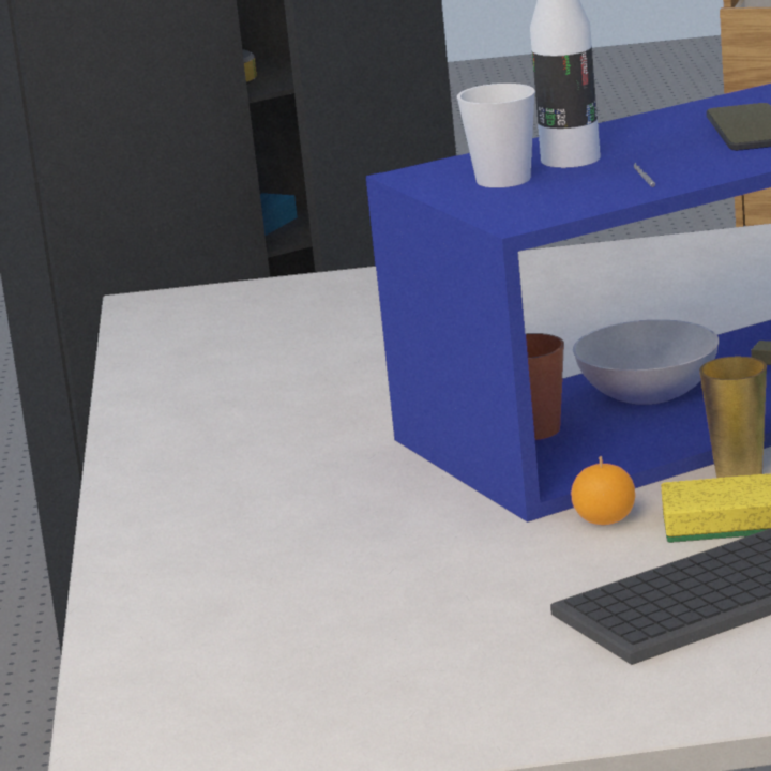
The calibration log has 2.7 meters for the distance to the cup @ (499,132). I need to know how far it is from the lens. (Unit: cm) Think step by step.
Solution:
Depth ≈ 270.0 cm, as given
No estimate is needed, so the answer is 270.0 cm.
